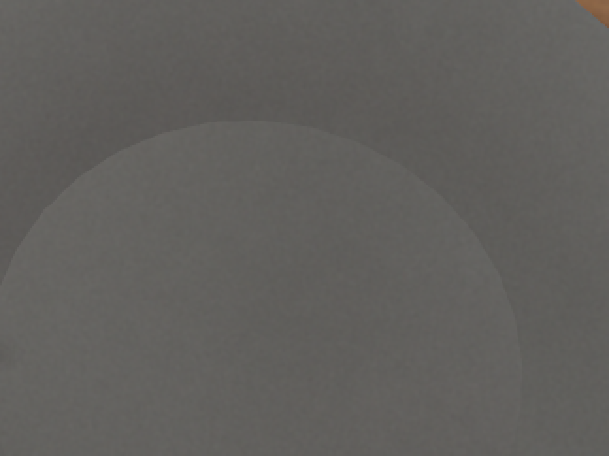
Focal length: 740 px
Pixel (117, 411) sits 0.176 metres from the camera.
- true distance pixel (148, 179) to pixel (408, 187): 0.057 metres
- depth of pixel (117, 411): 0.176 metres
